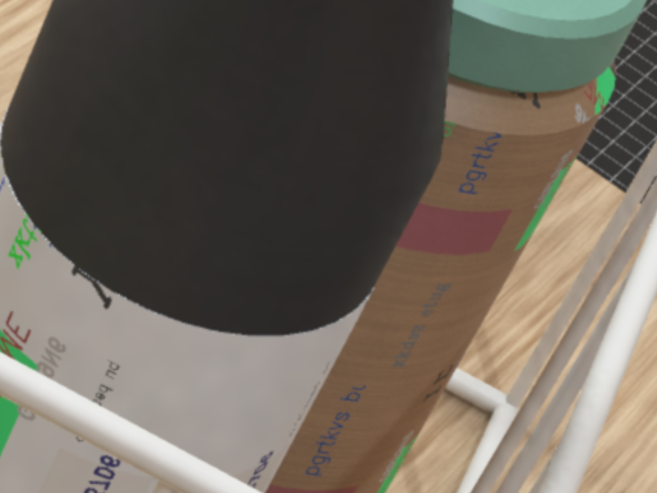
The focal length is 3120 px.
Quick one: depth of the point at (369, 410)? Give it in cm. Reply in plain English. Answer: Roughly 53 cm.
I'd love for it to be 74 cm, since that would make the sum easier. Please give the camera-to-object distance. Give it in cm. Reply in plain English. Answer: Somewhere near 53 cm.
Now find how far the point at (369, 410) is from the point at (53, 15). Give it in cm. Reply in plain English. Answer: It's about 11.9 cm.
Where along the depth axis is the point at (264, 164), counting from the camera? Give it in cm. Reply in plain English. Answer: Estimated at 42.2 cm.
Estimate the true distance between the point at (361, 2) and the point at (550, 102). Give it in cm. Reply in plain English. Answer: Around 8.6 cm, point to point.
